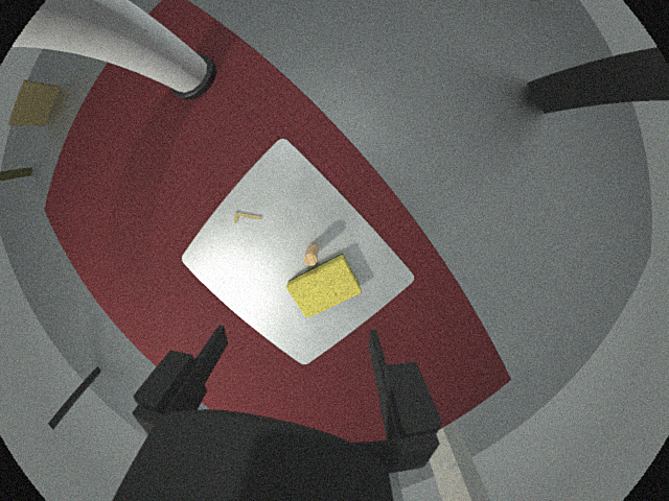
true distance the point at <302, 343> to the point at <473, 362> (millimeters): 443
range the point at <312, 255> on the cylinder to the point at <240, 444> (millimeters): 317
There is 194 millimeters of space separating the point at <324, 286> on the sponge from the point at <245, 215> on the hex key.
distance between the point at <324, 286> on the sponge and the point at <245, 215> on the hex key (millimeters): 194
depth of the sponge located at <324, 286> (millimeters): 425
